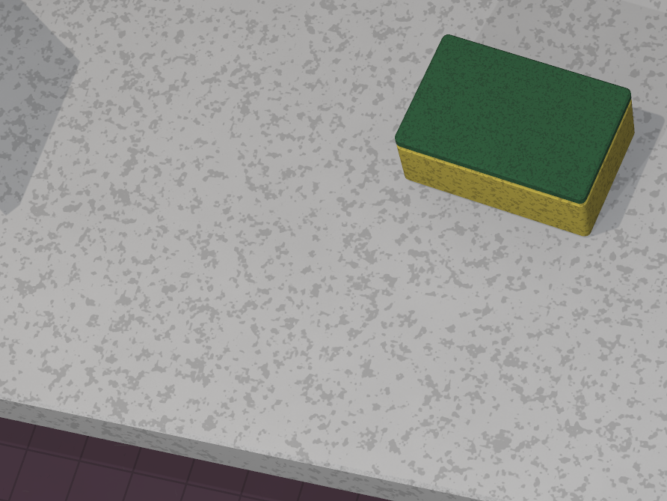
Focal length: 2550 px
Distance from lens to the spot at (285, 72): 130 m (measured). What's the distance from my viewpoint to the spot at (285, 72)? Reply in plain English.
I think there's been a mix-up: it looks like 129 cm, not 130 m.
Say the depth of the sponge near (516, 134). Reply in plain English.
About 120.7 cm from the camera.
